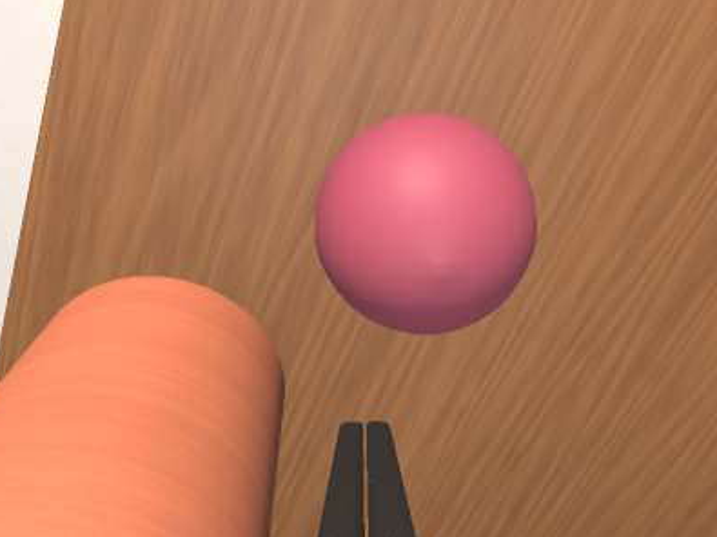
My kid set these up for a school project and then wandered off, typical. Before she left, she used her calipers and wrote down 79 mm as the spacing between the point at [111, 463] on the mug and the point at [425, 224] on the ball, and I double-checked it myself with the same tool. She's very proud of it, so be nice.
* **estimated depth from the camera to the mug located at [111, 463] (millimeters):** 123
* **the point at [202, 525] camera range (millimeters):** 124
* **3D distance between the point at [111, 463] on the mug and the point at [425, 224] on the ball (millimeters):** 79
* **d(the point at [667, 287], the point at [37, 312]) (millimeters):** 202
